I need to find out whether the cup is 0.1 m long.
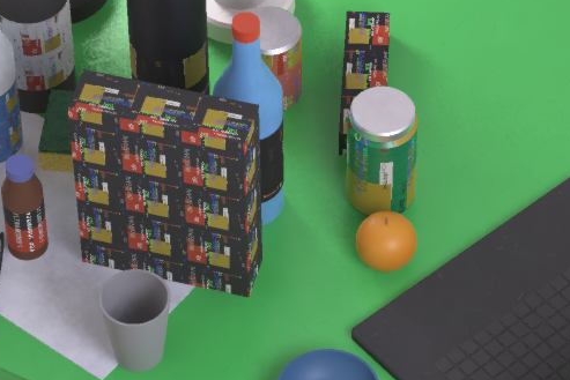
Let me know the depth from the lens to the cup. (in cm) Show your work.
Physical span ≈ 10.7 cm
Edges: (126, 271), (154, 365)
Apparent span = √((154 - 126)² + (365 - 271)²) = 98 px
Focal length ≈ 3240 px
Depth = focal length · physical span / apparent span = 3240 · 10.7 / 98 = 353.8 cm
